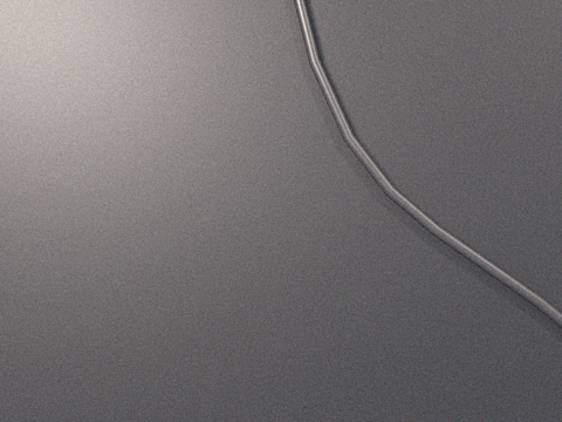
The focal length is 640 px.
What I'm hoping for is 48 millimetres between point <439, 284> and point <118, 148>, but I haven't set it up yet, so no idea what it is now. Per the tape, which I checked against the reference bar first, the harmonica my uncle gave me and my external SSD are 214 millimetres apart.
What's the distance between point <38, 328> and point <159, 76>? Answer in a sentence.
They're about 76 millimetres apart.

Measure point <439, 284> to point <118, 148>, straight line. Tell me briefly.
About 92 millimetres, straight-line.

